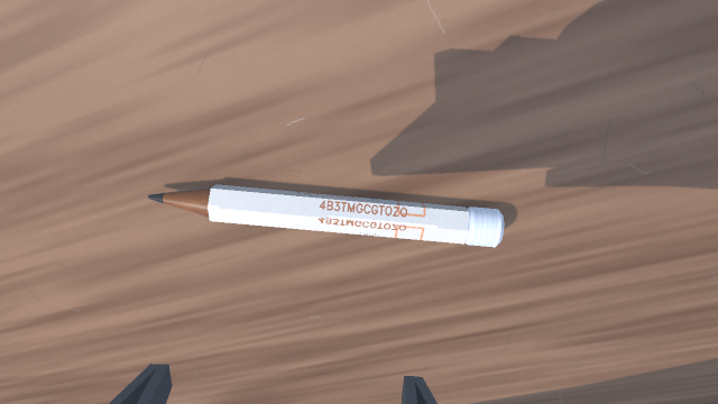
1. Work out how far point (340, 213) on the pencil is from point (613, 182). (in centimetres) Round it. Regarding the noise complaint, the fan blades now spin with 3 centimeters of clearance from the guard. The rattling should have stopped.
7 centimeters
